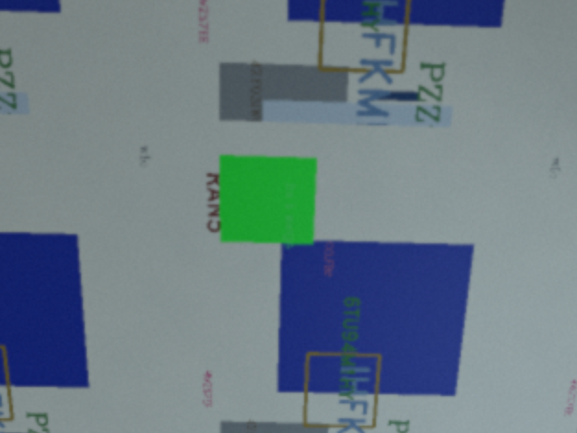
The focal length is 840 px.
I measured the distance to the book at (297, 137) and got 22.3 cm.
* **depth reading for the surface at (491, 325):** 24.5 cm.
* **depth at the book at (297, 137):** 22.3 cm.
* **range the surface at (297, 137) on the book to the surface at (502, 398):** 10.4 cm.
